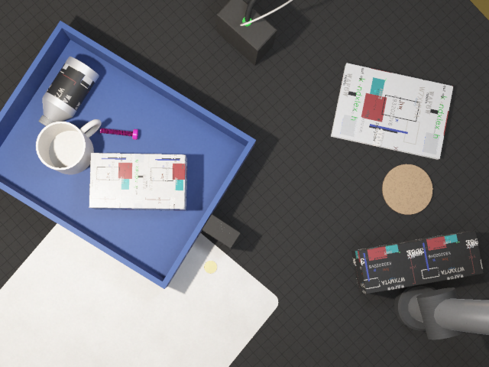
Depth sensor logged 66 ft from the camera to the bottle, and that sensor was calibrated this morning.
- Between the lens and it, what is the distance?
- That 66 ft doesn't fit this picture. I'd estimate 4.1 ft.
